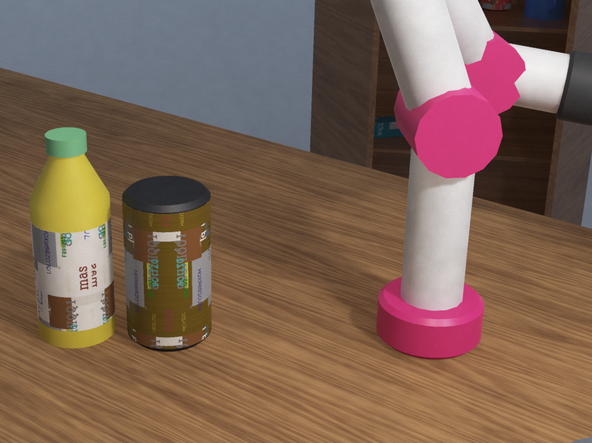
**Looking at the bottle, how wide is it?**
59 mm

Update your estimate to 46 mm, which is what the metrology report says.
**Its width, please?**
46 mm

